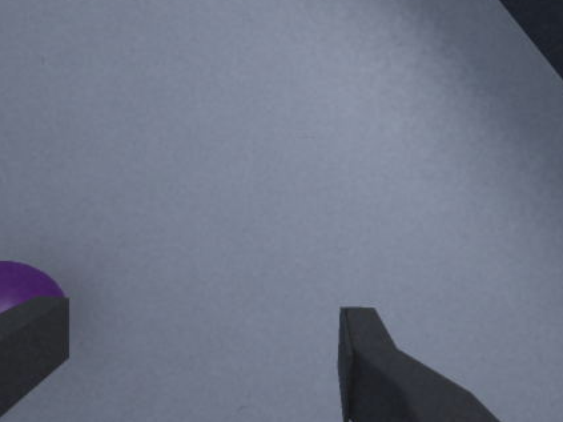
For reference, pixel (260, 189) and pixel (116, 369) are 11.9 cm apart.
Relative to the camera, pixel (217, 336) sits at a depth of 22.4 cm.
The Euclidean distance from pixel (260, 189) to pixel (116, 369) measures 11.9 cm.
